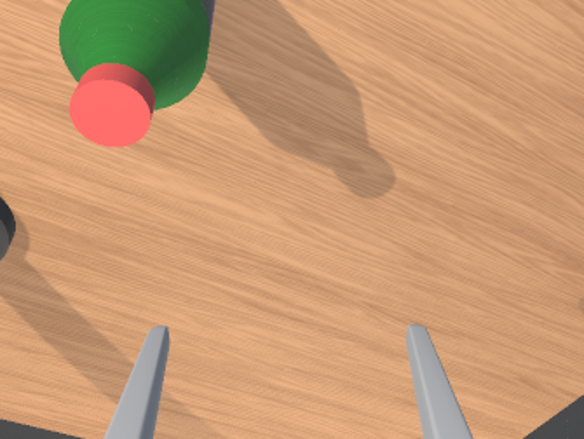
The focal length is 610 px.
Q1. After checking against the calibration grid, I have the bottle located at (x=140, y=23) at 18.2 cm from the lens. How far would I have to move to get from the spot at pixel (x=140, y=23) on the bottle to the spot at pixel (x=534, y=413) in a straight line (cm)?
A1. I get 50.4 cm.

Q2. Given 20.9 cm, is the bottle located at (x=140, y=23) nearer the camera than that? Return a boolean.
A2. True

